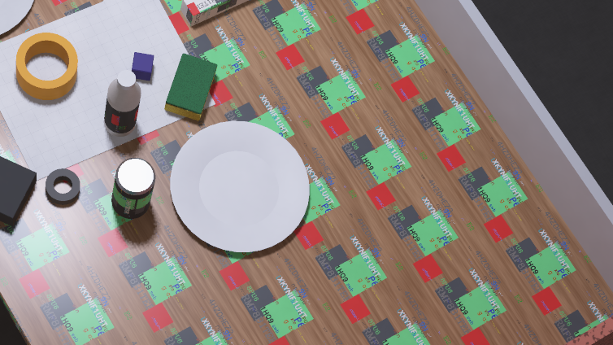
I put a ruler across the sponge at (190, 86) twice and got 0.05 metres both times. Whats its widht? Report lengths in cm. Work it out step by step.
Actual span ≈ 5.0 cm, as given
So the width is 5.0 cm.
